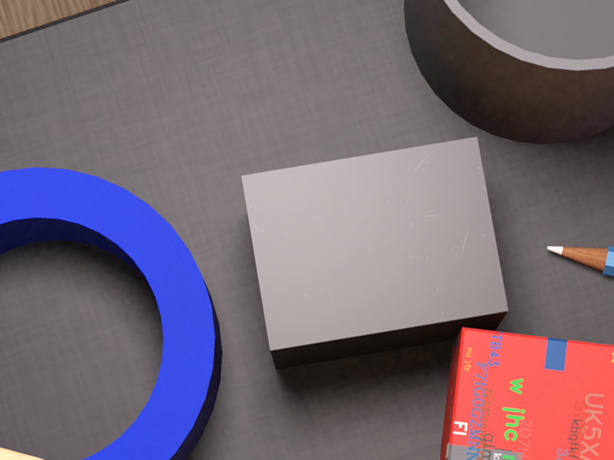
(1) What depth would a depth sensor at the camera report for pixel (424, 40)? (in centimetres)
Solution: ~72.4 centimeters.
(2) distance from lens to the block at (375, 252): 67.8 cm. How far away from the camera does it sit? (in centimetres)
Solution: 67.8 centimeters.
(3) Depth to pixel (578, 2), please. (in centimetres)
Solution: ~74.9 centimeters.
